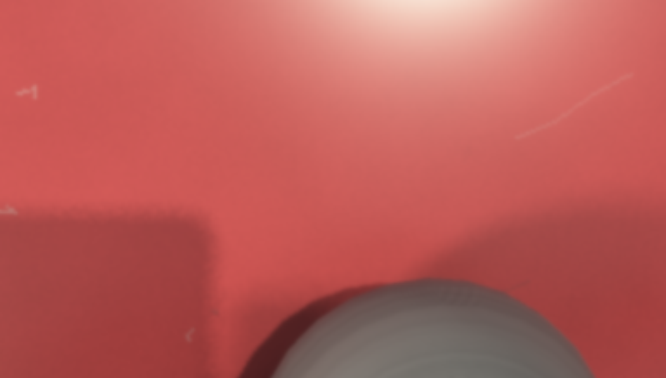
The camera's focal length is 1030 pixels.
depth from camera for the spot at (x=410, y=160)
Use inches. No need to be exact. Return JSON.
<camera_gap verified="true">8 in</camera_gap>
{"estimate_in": 8}

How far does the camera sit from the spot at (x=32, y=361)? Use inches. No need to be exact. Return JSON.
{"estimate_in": 8}

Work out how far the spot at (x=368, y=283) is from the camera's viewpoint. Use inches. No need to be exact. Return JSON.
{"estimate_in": 8}

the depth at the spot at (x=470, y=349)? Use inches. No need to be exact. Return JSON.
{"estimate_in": 6}

